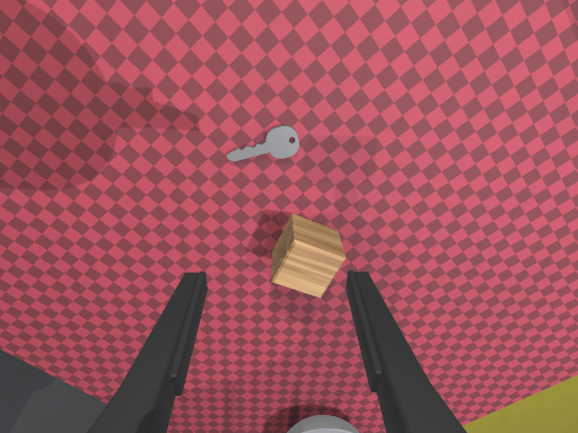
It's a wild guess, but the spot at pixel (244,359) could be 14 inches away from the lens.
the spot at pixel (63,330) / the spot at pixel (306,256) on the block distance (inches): 8.6
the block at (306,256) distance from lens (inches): 8.2
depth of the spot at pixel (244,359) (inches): 11.9
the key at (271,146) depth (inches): 8.1
